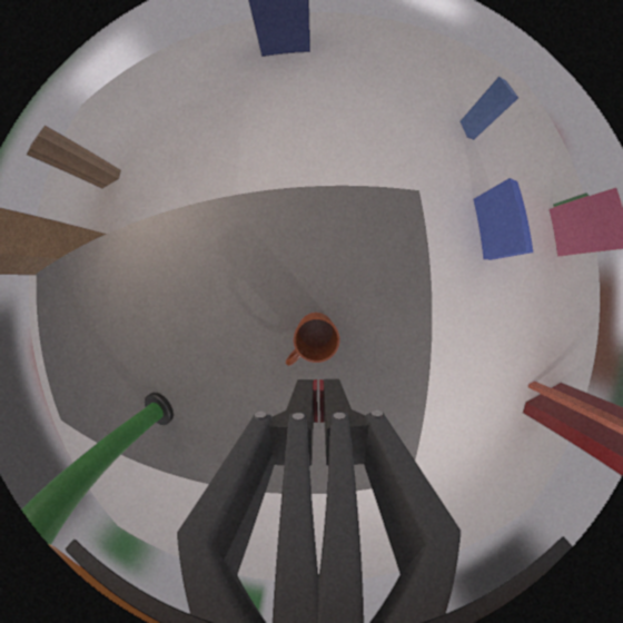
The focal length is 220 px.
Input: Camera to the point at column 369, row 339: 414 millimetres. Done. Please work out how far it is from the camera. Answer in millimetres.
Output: The depth is 414 millimetres.
